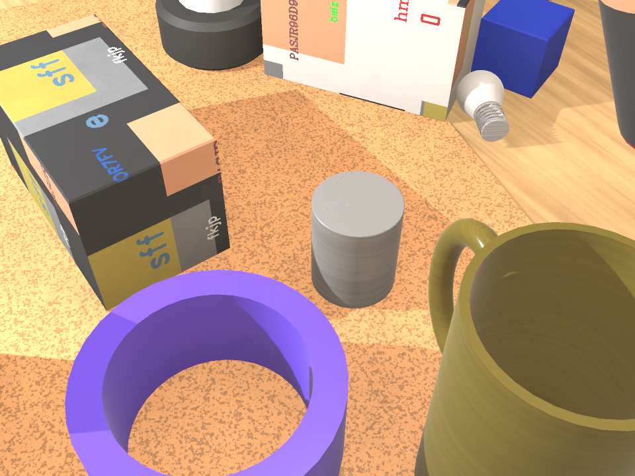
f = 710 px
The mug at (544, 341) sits 26 centimetres from the camera.
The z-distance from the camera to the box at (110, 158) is 30 centimetres.
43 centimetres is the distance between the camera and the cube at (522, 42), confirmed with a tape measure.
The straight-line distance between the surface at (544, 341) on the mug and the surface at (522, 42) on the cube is 23 centimetres.
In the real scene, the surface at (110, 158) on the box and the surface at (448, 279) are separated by 15 centimetres, point to point.
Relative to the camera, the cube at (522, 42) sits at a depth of 43 centimetres.
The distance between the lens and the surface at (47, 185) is 31 centimetres.
